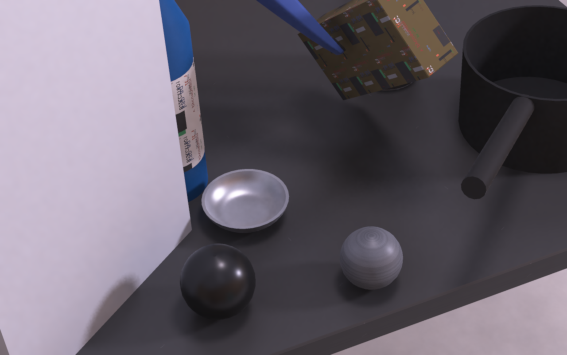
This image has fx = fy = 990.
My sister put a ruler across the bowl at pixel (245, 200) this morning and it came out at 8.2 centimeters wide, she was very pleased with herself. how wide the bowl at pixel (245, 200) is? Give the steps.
Real span = 8.2 cm, as given
So the width is 8.2 cm.
